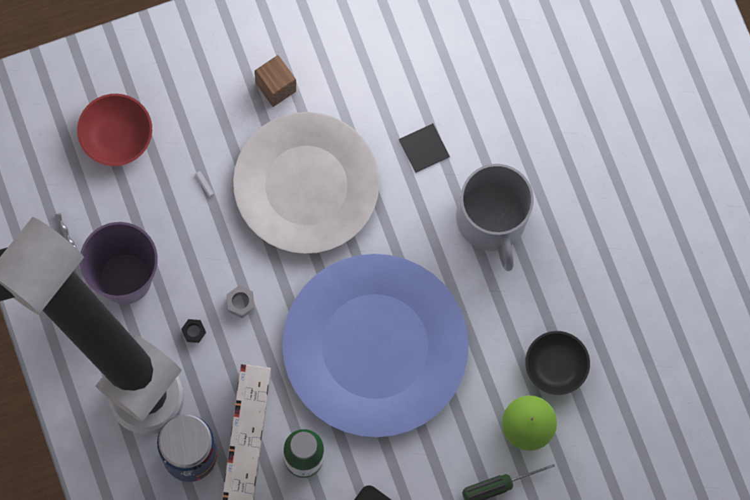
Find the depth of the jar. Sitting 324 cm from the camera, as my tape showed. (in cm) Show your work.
Depth ≈ 324.0 cm (your figure)
No estimate is needed, so the answer is 324.0 cm.
